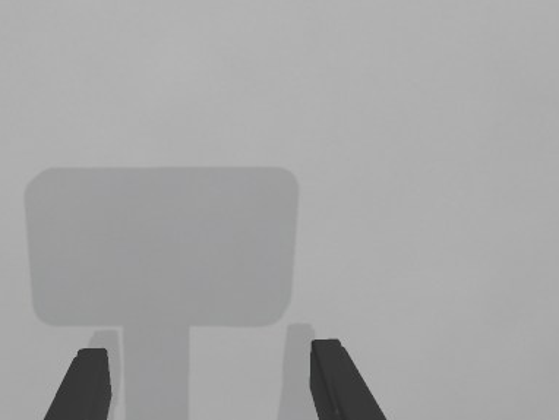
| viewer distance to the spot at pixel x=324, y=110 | 13 centimetres. |
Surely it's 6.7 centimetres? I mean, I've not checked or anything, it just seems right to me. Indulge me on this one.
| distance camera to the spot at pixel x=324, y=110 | 13 centimetres. |
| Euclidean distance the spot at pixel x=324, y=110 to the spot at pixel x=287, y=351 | 6.1 centimetres. |
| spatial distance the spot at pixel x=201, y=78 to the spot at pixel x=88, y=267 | 5.1 centimetres. |
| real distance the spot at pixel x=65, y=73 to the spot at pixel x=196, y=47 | 2.8 centimetres. |
